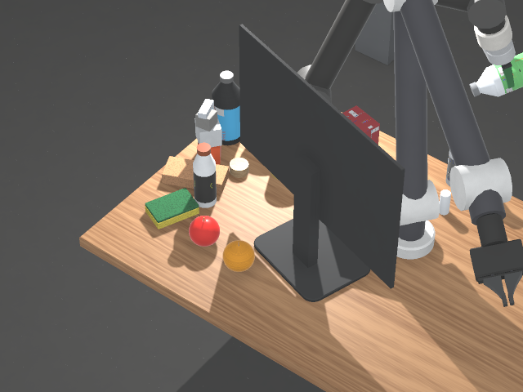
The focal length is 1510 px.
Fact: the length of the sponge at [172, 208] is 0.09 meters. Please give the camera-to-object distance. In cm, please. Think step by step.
Real size ≈ 9.0 cm (from the question)
Edge pixels: (149, 217), (193, 199)
Size in pixels = √((193 - 149)² + (217 - 199)²) = 48 px
Depth = focal length · real size / size in pixels = 1510 · 9.0 / 48 = 283.1 cm
